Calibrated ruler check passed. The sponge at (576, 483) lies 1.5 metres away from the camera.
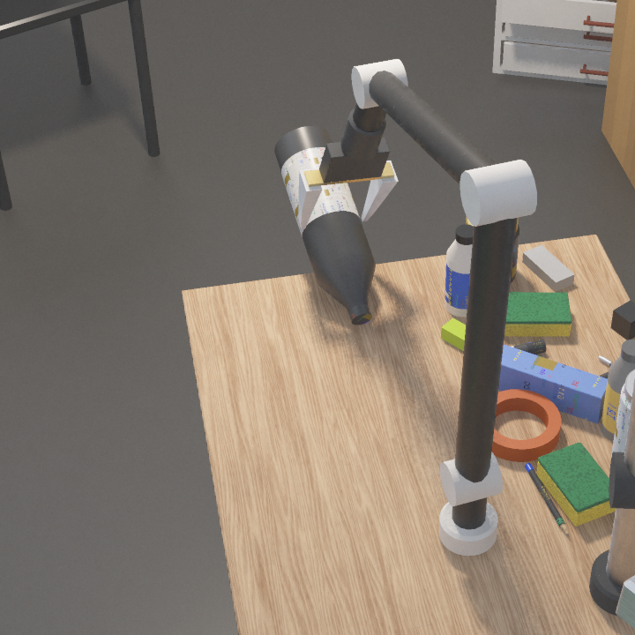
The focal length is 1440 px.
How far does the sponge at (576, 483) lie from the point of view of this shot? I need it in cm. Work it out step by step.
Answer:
Distance = 150.0 cm (from the question)
So the depth is 150.0 cm.
